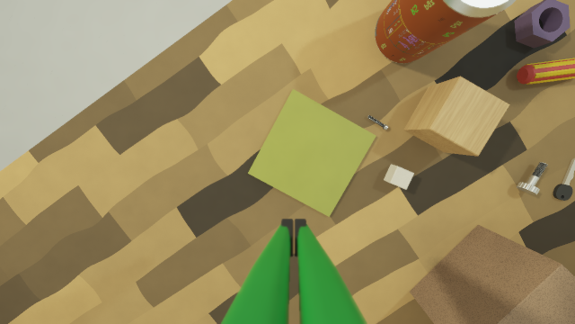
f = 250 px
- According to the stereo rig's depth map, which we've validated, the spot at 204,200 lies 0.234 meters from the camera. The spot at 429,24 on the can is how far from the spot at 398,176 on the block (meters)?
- 0.114 meters
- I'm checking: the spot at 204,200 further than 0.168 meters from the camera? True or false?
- True.
